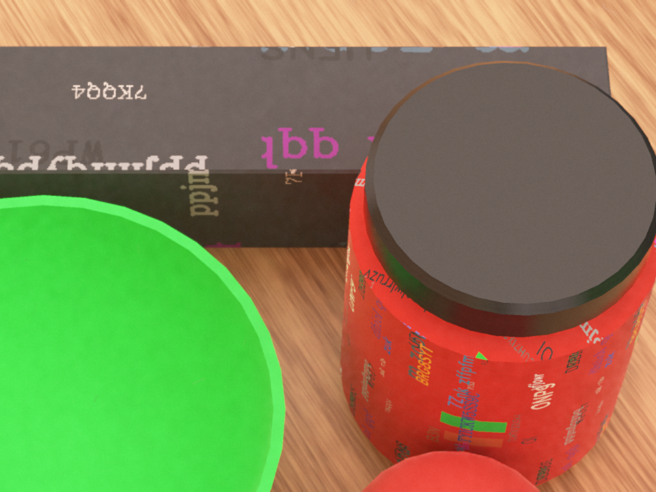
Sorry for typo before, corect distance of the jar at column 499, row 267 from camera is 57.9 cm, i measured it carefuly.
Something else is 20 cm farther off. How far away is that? 77.9 cm
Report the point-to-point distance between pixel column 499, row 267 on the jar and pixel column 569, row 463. 11.4 cm
